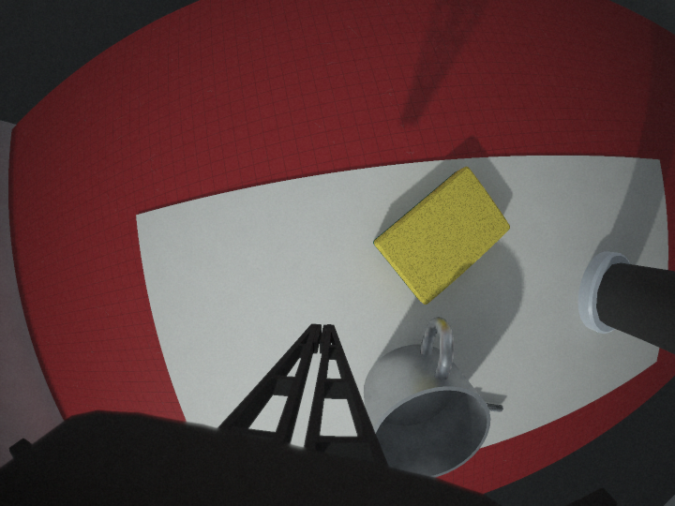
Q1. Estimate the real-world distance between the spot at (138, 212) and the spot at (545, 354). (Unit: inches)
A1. Straight line: 17.3 inches.

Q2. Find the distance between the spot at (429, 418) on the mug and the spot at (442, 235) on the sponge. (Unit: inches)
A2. Straight line: 7 inches.

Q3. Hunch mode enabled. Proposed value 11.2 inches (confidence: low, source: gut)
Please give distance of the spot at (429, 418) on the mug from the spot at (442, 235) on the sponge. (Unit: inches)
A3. About 7 inches apart.

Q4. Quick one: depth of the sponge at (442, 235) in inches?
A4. Maybe 8.3 inches.

